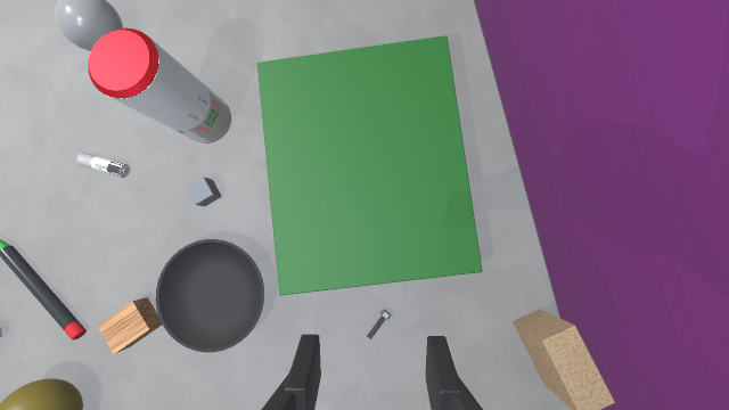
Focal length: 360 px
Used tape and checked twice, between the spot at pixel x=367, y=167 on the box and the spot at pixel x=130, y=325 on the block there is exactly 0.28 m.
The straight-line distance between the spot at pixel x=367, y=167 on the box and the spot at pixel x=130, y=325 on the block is 0.28 m.
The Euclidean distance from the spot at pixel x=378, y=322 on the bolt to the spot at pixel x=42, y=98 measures 0.449 m.
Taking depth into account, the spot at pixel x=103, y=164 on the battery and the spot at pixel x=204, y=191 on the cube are 0.119 m apart.
